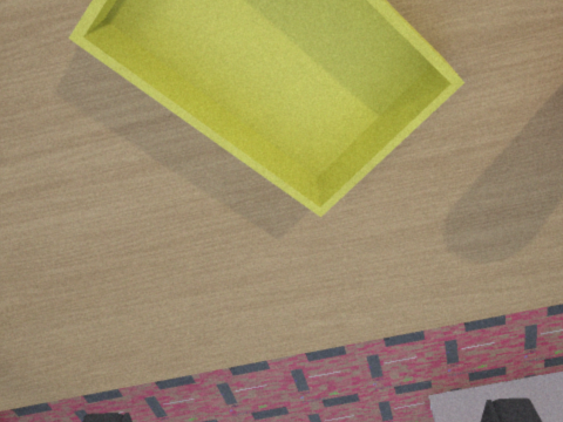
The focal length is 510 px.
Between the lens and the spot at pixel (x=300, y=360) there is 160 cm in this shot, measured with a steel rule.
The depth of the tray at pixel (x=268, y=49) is 37 cm.
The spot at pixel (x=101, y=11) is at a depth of 31 cm.
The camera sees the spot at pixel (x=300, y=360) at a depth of 160 cm.
